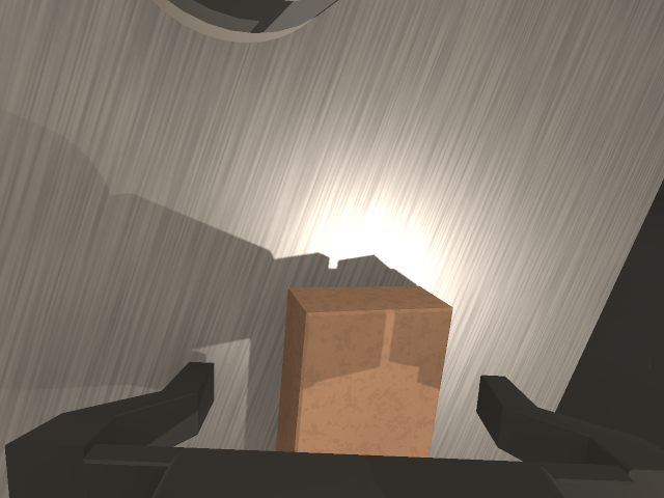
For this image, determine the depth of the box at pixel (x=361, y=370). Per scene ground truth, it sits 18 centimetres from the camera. 18 centimetres.
